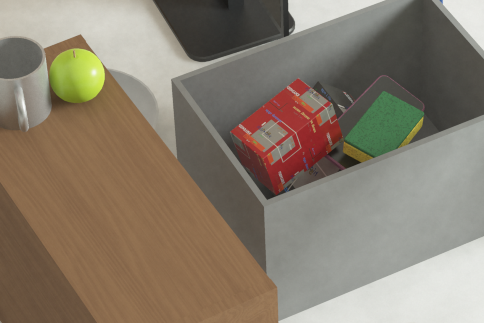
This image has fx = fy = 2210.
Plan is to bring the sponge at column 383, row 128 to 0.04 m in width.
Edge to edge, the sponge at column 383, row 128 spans 0.07 m.
